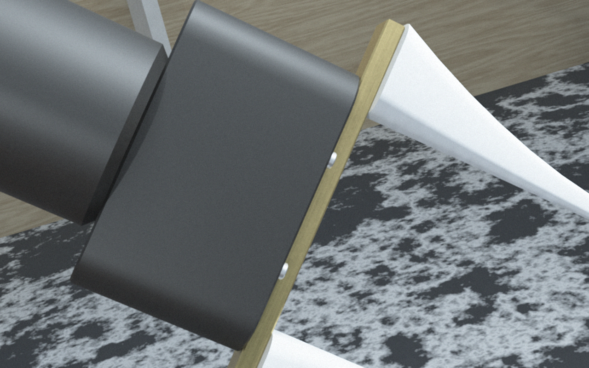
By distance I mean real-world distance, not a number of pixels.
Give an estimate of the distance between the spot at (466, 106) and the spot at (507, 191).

Roughly 2412 mm.

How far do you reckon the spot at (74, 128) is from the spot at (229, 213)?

Roughly 48 mm.

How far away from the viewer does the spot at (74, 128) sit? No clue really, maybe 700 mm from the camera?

Roughly 232 mm.

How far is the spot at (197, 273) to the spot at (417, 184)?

Roughly 2614 mm.

